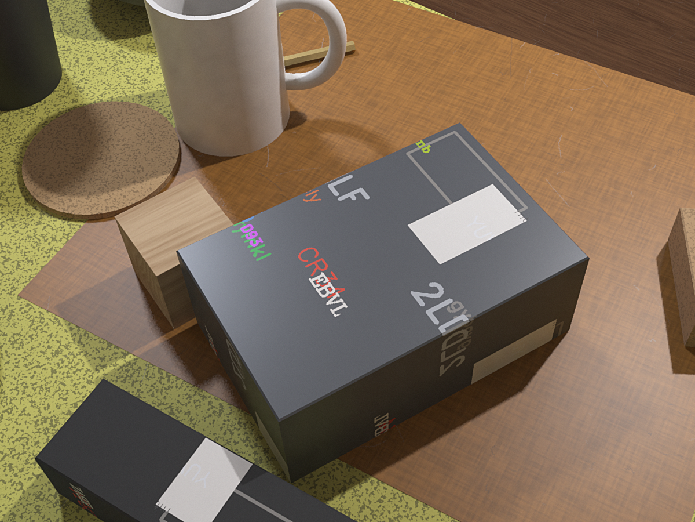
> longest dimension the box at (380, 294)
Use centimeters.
Roughly 16.5 cm.
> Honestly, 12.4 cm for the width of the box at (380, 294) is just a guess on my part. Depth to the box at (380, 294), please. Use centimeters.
Roughly 40.1 cm.
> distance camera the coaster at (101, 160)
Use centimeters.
Roughly 53.5 cm.
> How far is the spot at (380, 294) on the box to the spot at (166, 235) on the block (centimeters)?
Roughly 11.4 cm.
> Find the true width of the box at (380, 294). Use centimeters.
Roughly 11.6 cm.
